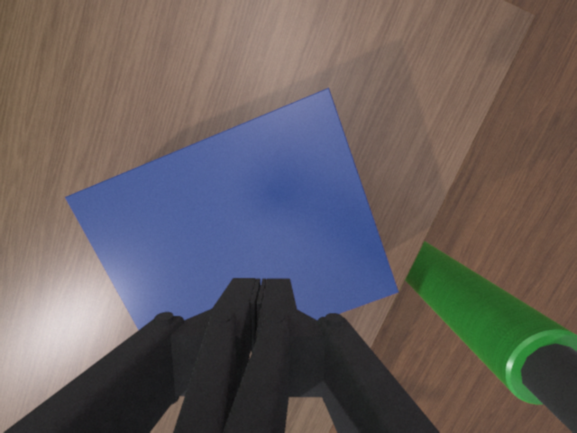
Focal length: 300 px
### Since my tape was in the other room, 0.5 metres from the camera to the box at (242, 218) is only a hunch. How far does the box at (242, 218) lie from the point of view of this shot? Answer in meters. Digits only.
0.22

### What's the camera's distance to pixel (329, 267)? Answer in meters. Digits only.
0.229

